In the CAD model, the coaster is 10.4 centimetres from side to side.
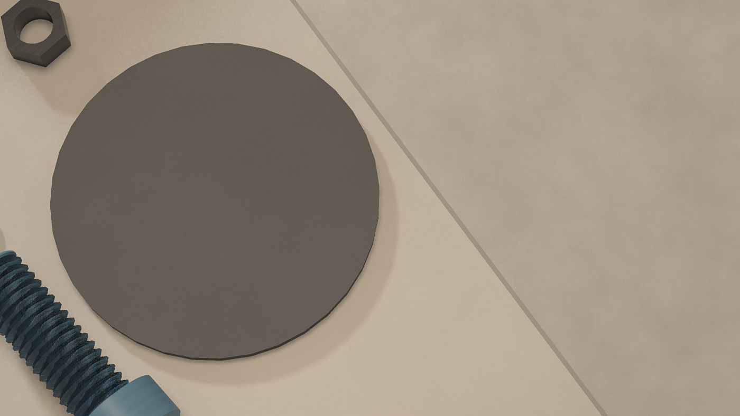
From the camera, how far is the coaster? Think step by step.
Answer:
Real span: about 10.4 cm (your figure)
Edges: (51, 197), (378, 206)
Apparent span = sqrt((378 - 51)^2 + (206 - 197)^2) = 327 px
Focal length: about 1530 px
Distance = focal length * real span / apparent span = 1530 * 10.4 / 327 = 48.7 cm
